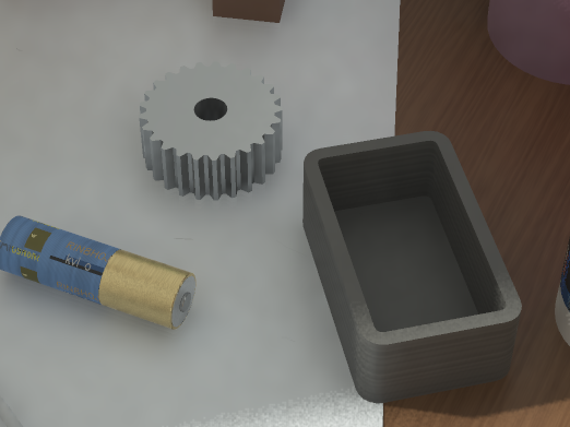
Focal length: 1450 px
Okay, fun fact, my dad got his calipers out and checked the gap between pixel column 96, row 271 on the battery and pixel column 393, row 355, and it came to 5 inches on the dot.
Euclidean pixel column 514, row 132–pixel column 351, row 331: 6 inches.
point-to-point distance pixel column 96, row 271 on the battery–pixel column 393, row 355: 5 inches.
